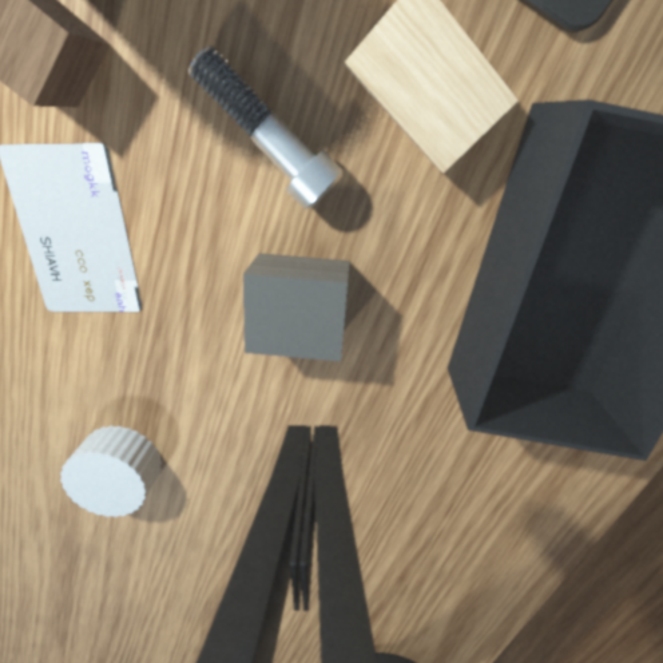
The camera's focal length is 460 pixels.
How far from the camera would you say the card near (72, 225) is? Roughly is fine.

Close to 24 centimeters.

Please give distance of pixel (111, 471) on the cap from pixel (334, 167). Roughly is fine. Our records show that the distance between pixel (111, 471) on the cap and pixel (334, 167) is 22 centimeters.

Straight line: 22 centimeters.

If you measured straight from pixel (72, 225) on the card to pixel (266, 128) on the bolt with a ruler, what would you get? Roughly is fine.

It comes to 12 centimeters.

